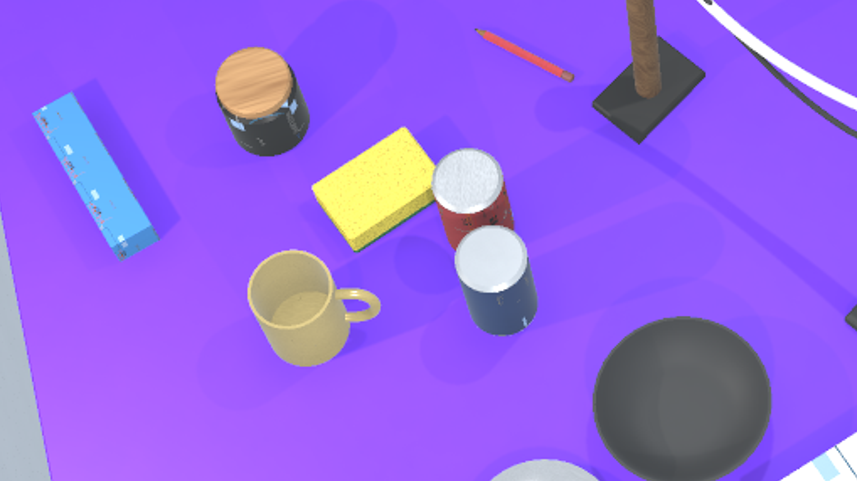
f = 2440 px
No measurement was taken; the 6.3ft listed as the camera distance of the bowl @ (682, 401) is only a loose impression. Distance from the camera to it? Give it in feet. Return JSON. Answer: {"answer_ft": 7.5}
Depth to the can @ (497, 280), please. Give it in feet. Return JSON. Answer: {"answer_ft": 7.2}
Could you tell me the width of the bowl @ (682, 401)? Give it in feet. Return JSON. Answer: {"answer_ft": 0.5}
